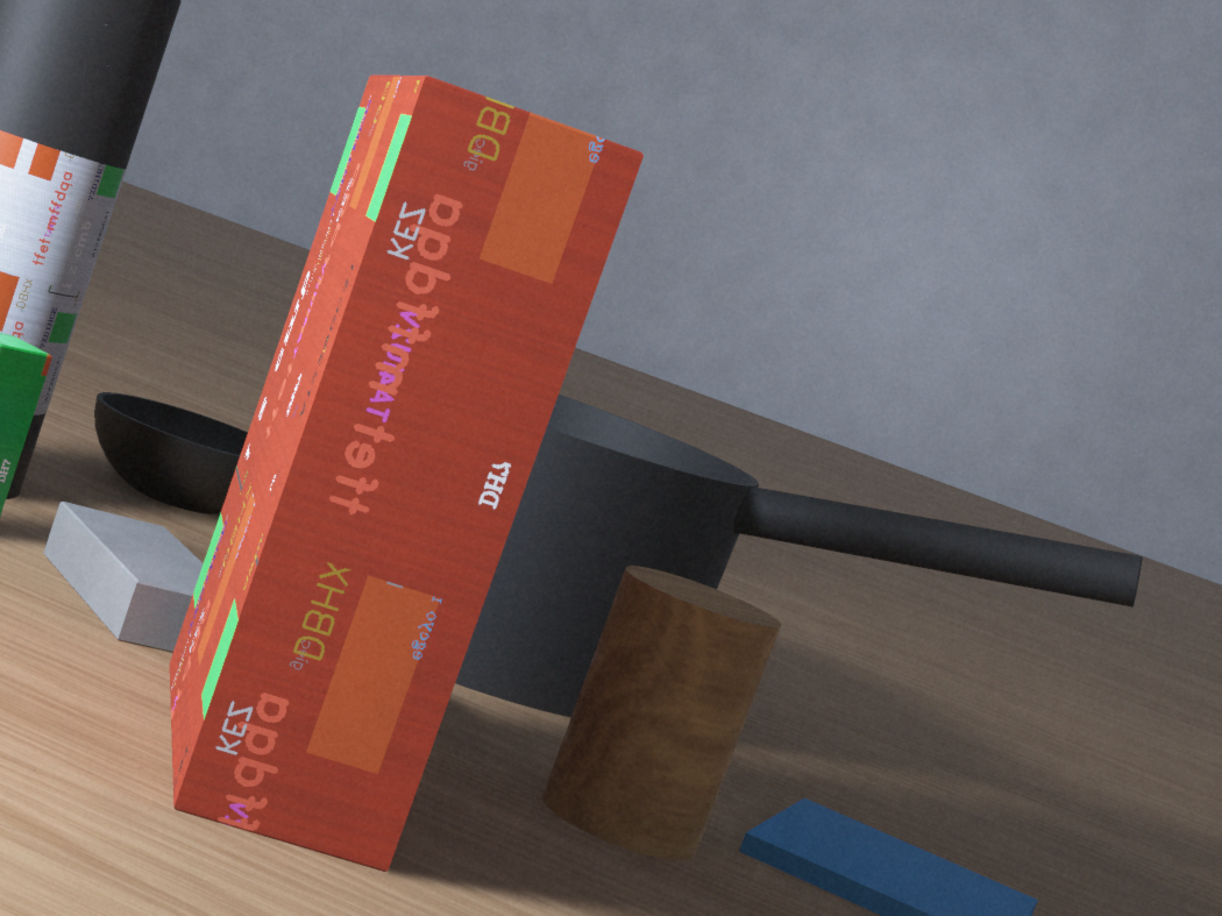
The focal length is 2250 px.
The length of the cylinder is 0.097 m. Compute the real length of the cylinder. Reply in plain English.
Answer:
0.097 m.
